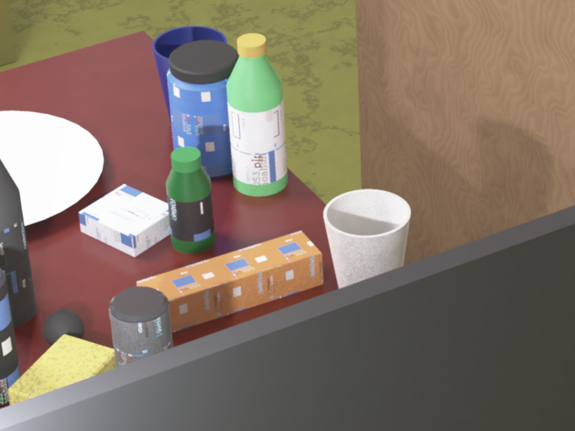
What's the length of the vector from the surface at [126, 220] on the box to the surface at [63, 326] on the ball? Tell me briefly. My estimate is 0.2 m.
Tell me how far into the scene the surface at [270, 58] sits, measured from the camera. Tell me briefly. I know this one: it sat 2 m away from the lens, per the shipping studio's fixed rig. It's 2 m away.
